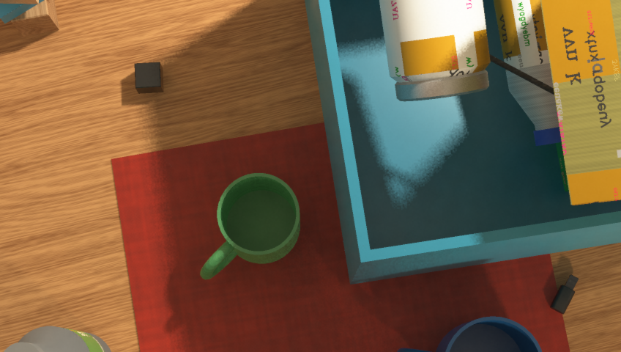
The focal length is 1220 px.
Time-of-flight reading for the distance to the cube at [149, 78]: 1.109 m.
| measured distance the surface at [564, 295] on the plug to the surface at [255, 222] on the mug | 0.286 m |
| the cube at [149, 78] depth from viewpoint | 1.109 m |
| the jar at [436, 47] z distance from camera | 0.914 m |
